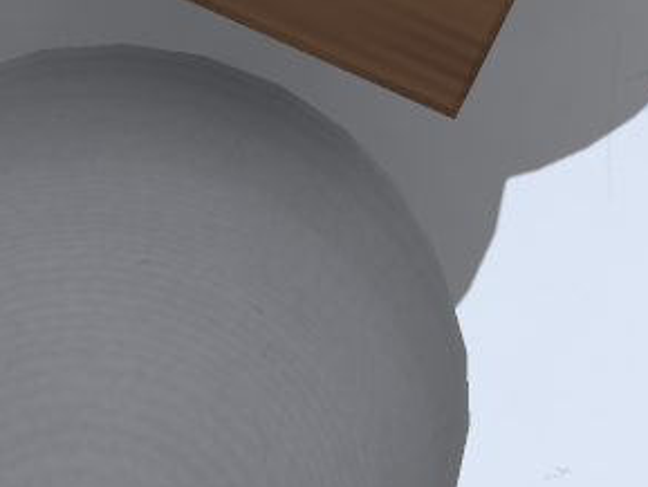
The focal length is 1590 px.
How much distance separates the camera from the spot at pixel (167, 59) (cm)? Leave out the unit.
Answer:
14.1
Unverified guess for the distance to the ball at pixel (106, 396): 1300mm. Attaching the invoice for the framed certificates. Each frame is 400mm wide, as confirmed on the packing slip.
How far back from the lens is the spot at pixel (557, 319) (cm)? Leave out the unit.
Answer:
18.7
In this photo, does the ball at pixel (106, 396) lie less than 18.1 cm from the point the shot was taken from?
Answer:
Yes.
